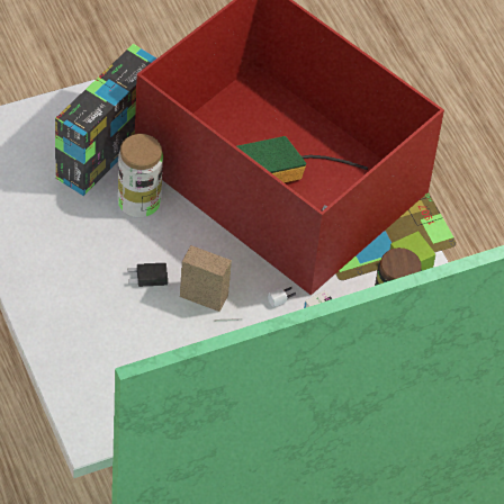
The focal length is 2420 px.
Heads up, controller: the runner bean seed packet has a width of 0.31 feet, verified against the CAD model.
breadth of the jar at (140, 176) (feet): 0.2
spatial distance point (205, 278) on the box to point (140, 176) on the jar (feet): 0.7
